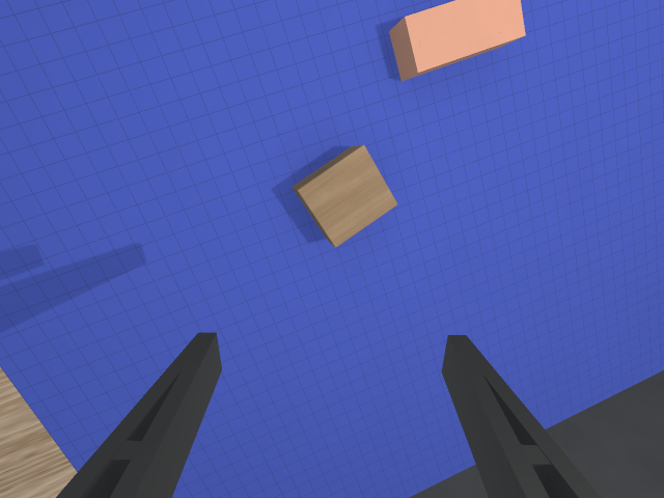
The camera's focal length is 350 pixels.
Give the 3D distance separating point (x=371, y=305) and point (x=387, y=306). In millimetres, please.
approximately 14 millimeters
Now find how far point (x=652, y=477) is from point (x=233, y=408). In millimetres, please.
approximately 573 millimeters
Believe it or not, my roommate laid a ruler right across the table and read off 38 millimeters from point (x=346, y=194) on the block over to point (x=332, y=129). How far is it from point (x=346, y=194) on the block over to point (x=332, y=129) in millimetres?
38 millimeters
